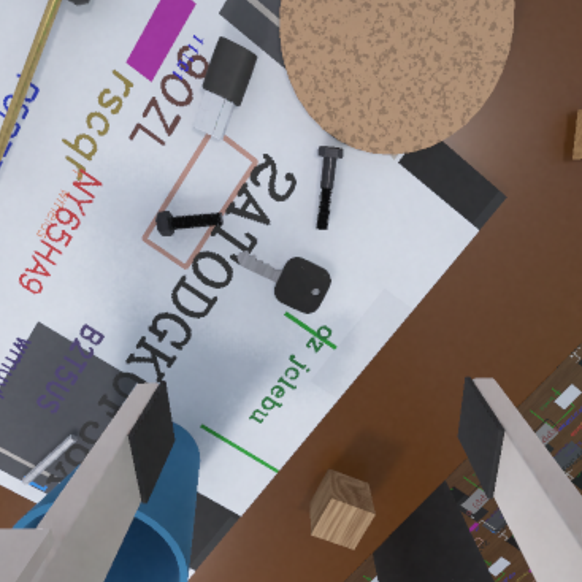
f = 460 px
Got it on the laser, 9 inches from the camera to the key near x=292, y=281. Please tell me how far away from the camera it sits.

9 inches.

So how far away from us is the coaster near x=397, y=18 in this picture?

8 inches.

